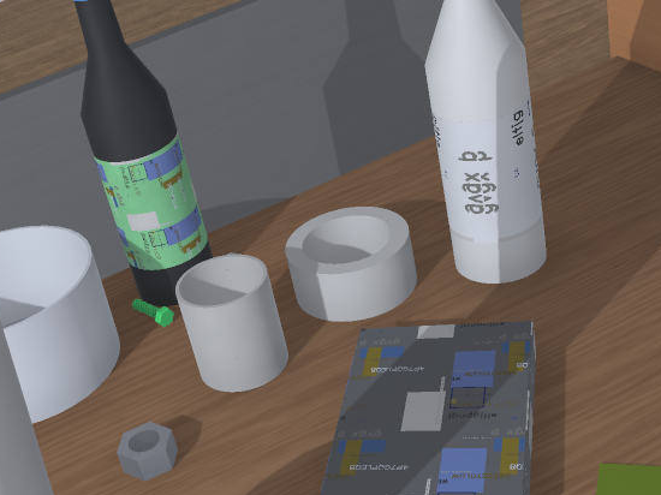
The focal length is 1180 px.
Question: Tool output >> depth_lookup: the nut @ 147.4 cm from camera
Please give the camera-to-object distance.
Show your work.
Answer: Depth = 147.4 cm (from the question)
Answer: 147.4 cm
